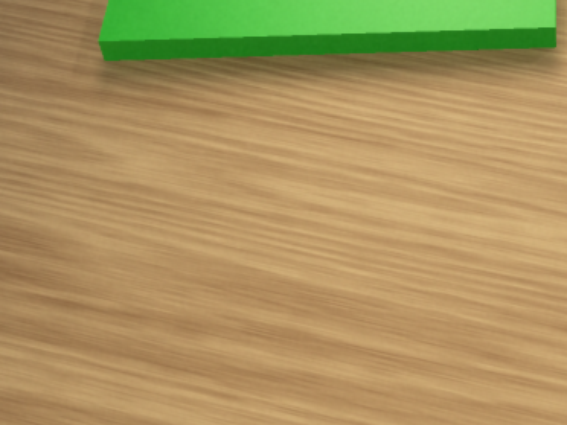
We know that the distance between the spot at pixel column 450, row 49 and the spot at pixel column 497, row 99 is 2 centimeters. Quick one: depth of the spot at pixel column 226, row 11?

Approx. 39.4 centimeters.

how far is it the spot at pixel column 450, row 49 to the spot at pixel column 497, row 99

2 centimeters.

